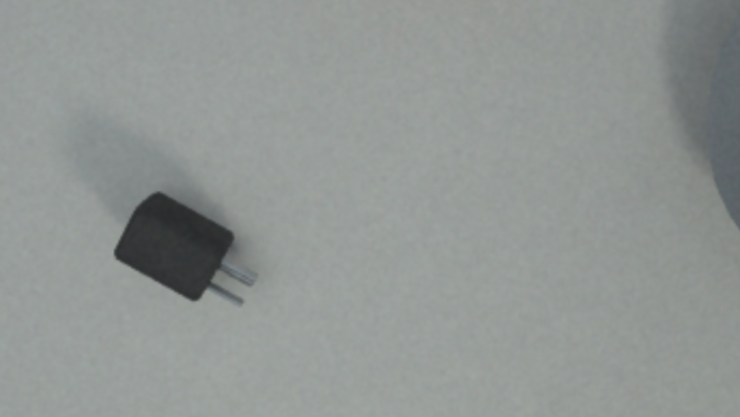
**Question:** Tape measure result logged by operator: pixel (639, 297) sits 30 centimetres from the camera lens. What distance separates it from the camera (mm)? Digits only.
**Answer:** 300

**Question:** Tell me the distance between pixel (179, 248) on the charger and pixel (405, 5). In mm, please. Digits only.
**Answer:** 103

